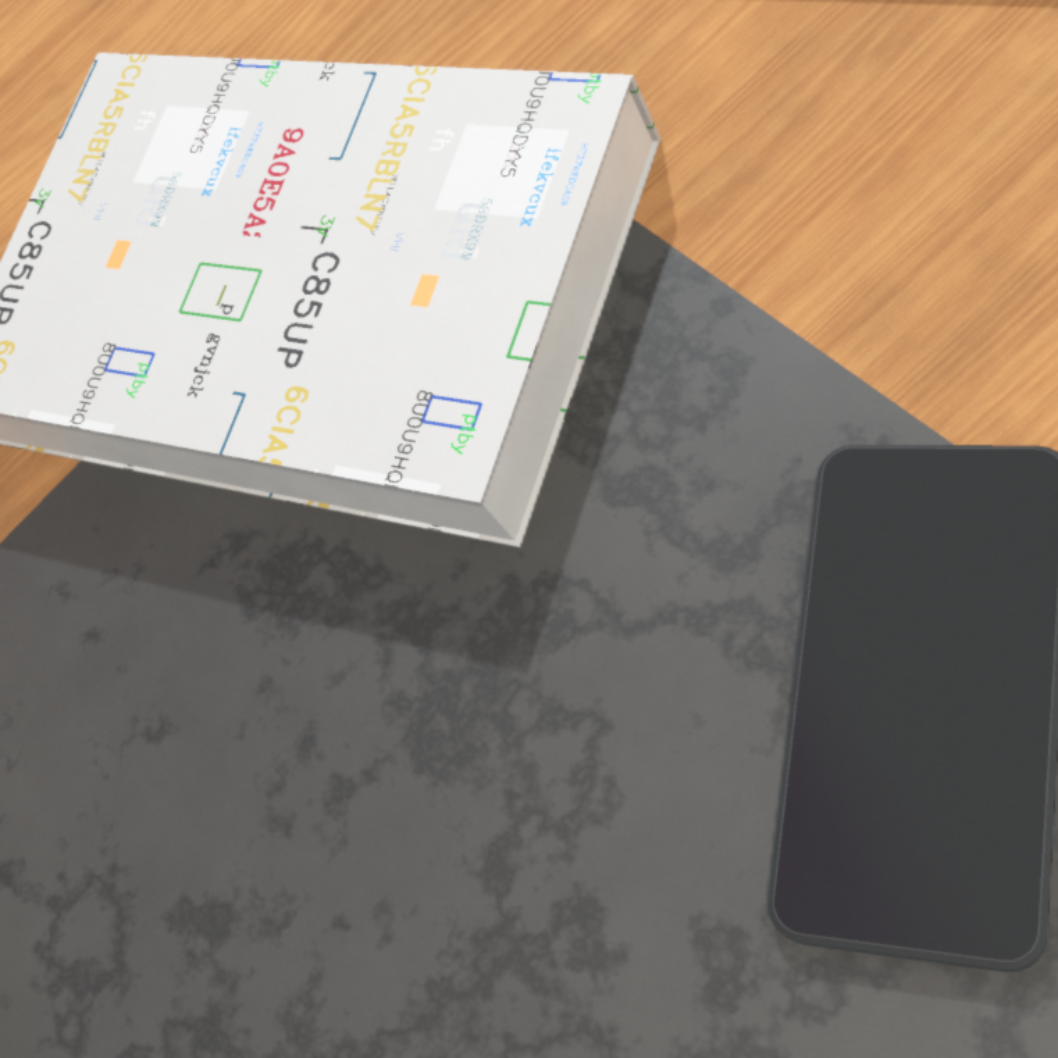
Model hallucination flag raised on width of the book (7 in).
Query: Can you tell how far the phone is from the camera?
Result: ~17 in
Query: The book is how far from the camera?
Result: ~21 in
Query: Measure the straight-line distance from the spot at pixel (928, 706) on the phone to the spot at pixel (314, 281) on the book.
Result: ~9 in
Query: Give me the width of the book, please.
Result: ~6 in
